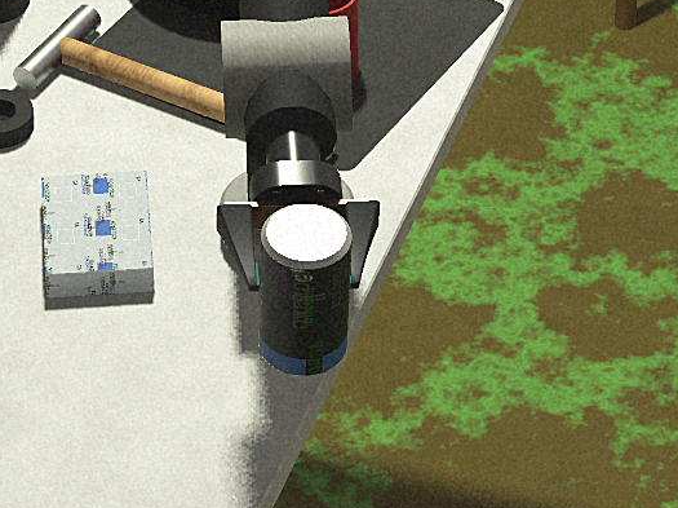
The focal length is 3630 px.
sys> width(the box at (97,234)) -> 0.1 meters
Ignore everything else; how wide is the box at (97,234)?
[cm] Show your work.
Physical size ≈ 10.0 cm, as given
Answer: 10.0 cm
